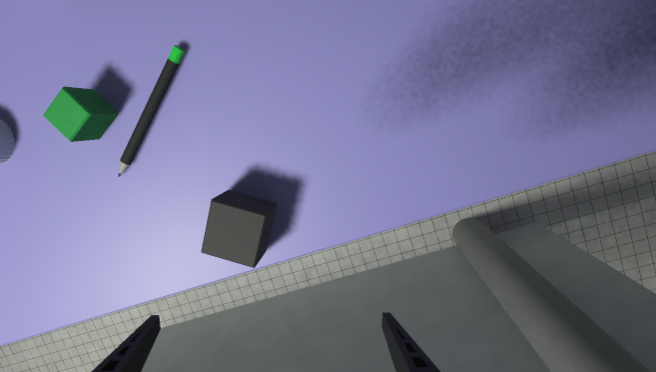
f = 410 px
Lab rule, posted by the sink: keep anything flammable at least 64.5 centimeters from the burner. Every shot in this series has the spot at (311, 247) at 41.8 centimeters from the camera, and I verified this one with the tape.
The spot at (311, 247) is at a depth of 41.8 centimeters.
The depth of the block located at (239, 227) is 36.5 centimeters.
